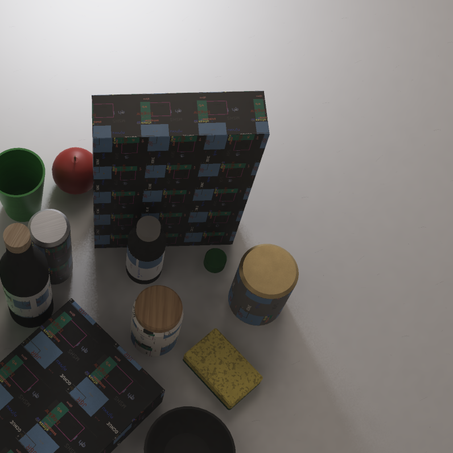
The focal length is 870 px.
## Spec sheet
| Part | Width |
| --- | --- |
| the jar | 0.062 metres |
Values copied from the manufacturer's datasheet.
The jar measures 0.062 metres across.
